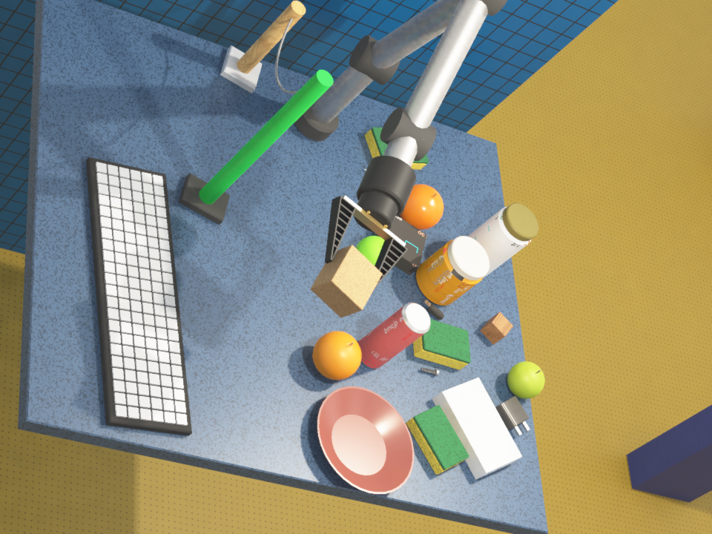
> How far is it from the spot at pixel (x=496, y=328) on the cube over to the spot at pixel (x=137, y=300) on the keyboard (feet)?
2.2 feet
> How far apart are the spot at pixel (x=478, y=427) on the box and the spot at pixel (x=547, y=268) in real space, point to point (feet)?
5.8 feet
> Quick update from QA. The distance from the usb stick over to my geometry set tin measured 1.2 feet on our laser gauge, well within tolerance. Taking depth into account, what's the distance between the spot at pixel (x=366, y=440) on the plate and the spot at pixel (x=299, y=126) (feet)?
1.8 feet
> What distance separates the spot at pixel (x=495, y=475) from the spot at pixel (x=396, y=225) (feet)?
1.5 feet
